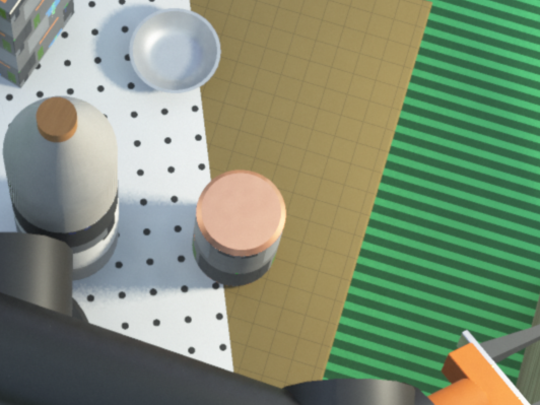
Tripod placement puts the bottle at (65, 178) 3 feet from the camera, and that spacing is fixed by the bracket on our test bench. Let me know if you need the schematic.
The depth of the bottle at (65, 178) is 3 feet.
